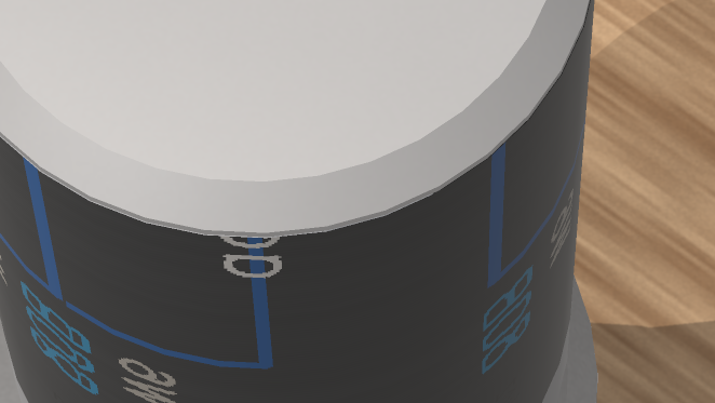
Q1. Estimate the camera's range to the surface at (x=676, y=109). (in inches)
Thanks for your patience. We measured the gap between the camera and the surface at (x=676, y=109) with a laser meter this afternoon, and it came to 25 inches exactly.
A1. 25 inches

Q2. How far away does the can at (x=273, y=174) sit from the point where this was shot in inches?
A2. 16 inches

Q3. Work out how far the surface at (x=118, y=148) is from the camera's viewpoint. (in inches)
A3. 16 inches

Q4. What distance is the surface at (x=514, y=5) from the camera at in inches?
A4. 16 inches

